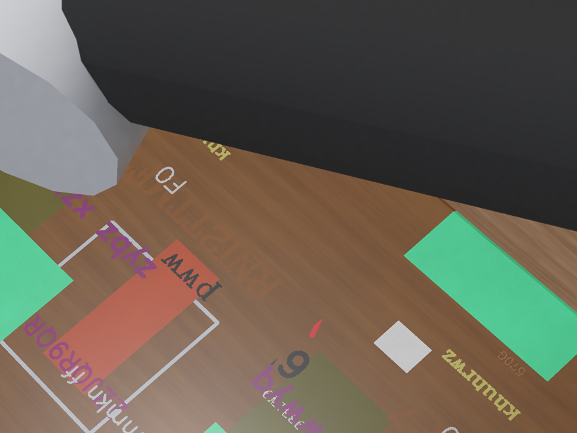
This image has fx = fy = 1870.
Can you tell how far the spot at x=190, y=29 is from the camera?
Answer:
0.457 m or so.
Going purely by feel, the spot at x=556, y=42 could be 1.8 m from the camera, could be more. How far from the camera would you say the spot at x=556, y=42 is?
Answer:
That's 0.389 m.
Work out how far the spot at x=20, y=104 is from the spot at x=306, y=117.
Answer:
~0.1 m
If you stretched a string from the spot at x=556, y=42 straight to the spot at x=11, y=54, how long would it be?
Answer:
That's roughly 0.157 m.
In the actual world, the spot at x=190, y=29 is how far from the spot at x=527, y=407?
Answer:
~0.403 m
